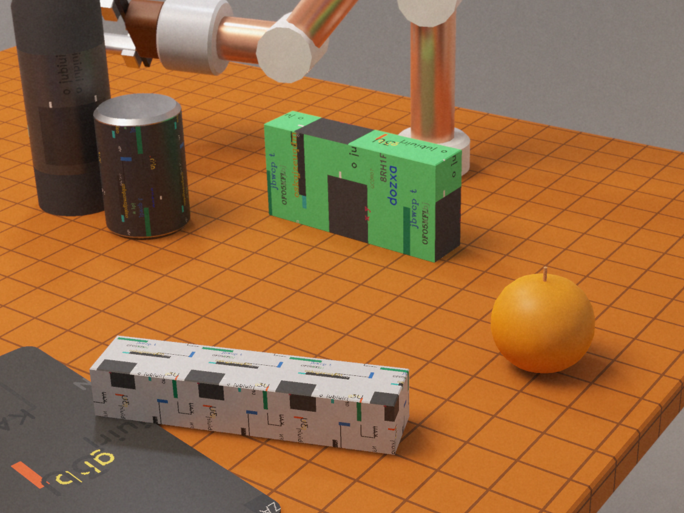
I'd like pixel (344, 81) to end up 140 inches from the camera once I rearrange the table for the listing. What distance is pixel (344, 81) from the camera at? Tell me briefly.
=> Measured from the camera, pixel (344, 81) is 160.2 inches away.
